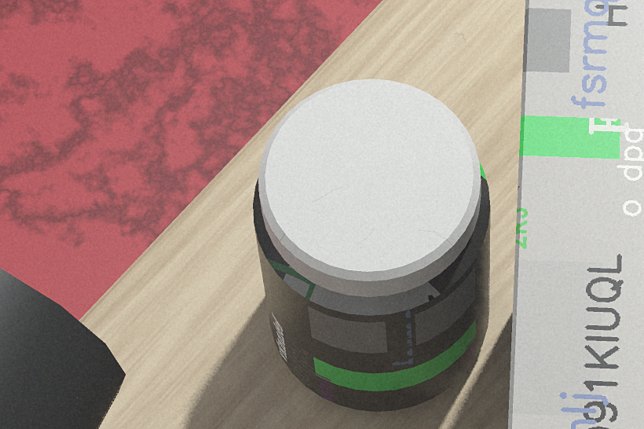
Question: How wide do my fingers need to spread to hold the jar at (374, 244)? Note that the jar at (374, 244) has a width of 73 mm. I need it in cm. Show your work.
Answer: Physical span = 7.3 cm (given)
There's nothing to calculate: the width is 7.3 cm.
